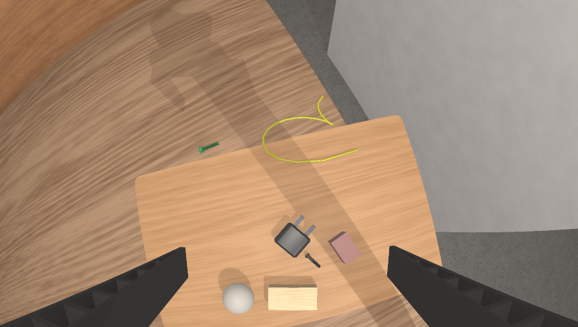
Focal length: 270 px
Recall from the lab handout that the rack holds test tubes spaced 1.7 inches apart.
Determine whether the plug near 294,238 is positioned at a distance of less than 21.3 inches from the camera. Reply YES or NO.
YES
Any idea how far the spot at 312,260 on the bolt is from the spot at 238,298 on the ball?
Approximately 4.8 inches
